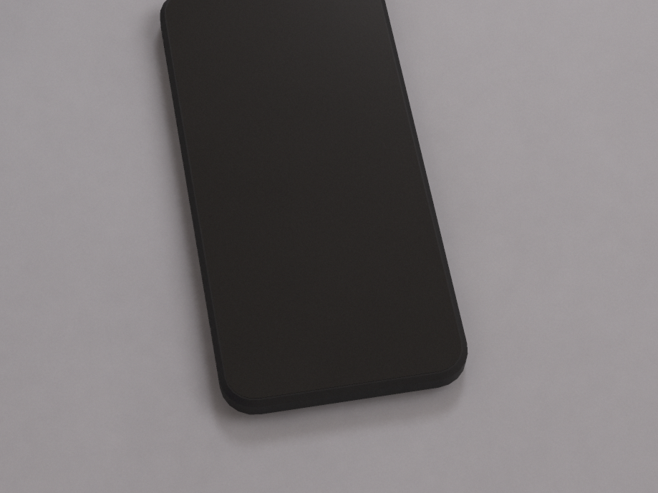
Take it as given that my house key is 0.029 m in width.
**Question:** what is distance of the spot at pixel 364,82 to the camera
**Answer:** 0.562 m

